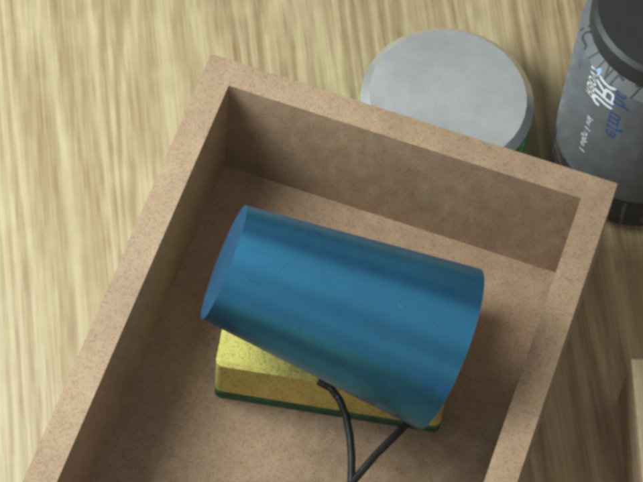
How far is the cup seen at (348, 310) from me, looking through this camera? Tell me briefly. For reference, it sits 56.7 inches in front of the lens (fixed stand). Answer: I'll go with the given 56.7 inches.
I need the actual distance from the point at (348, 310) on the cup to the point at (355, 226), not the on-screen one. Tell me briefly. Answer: Straight line: 7.6 inches.
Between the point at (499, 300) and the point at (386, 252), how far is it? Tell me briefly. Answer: It comes to 6.4 inches.
